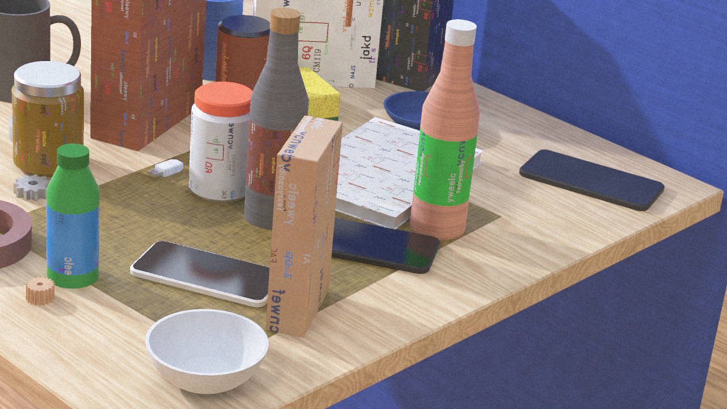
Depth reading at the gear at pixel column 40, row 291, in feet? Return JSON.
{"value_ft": 4.9}
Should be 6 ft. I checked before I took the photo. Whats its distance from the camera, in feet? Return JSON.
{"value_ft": 6}
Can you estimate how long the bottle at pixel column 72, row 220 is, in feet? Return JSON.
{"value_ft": 0.6}
